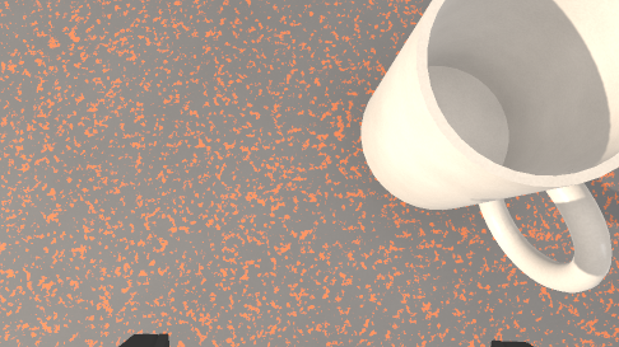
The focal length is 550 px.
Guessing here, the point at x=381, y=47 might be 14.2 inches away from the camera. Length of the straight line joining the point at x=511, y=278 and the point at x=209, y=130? approximately 5.9 inches
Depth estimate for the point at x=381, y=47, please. approximately 10.2 inches
